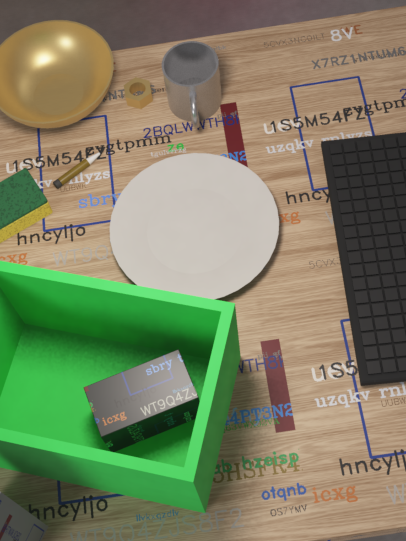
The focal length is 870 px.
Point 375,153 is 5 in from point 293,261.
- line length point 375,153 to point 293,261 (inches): 5
